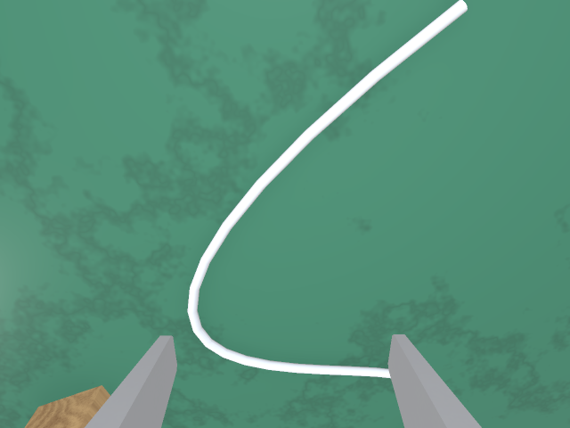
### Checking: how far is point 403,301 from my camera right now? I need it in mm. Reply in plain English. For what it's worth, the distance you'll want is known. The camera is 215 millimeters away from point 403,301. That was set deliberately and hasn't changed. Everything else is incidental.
No need to estimate: it's 215 millimeters.

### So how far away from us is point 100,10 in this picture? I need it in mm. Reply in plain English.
149 millimeters.

